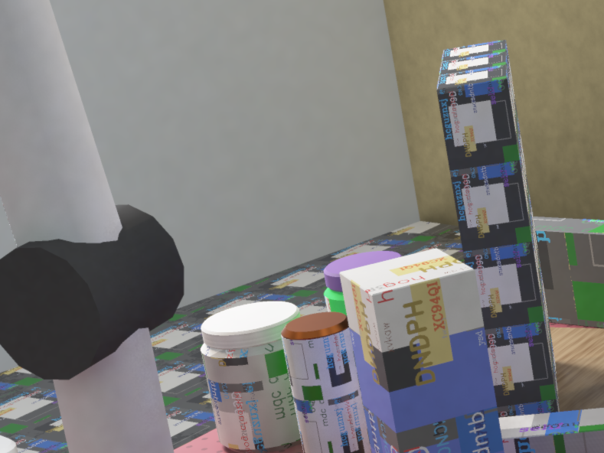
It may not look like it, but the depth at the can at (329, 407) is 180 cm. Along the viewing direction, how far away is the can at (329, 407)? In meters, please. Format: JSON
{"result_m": 1.8}
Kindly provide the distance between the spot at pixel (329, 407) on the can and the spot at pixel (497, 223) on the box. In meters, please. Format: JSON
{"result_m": 0.24}
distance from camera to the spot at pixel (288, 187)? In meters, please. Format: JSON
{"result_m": 7.19}
